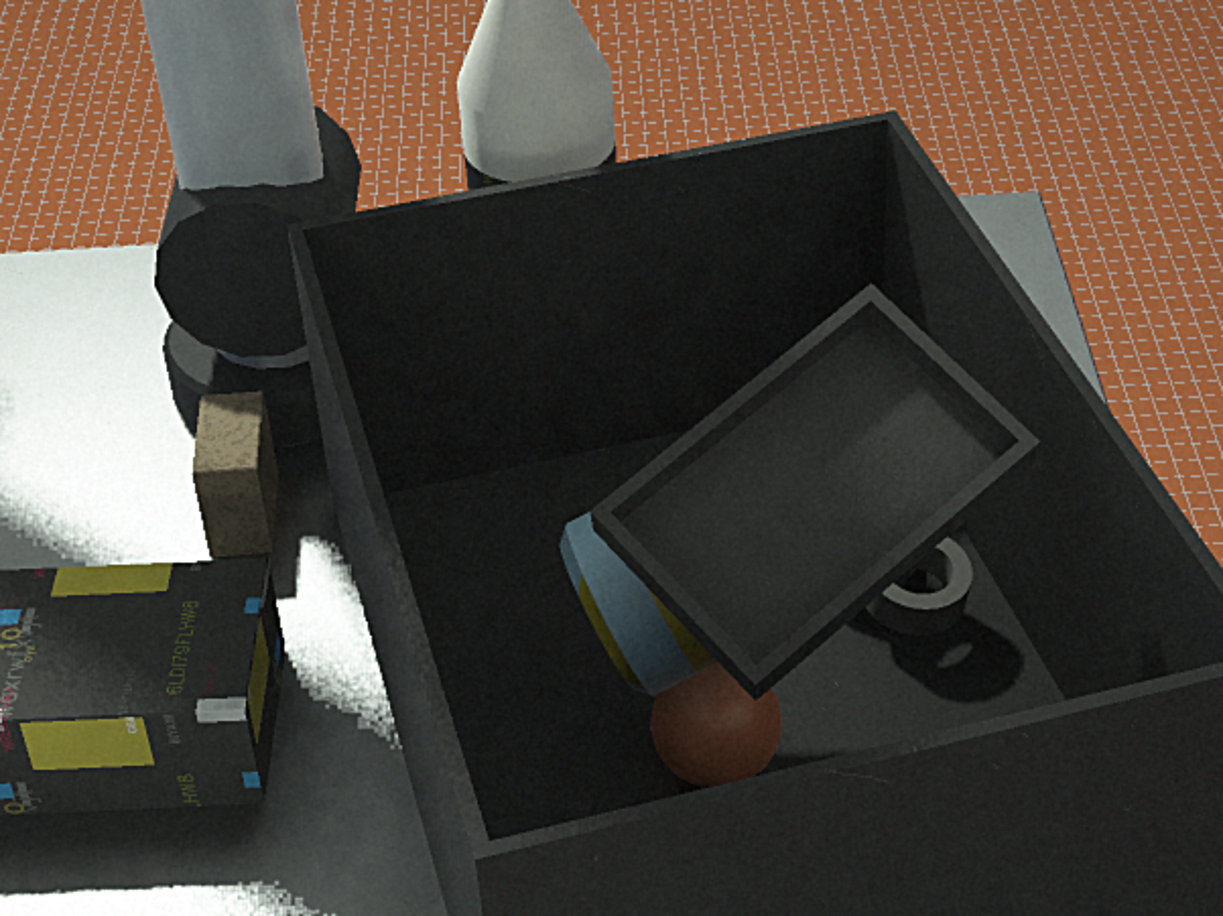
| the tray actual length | 15.8 centimeters. |
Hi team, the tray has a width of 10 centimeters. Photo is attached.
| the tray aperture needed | 10 centimeters. |
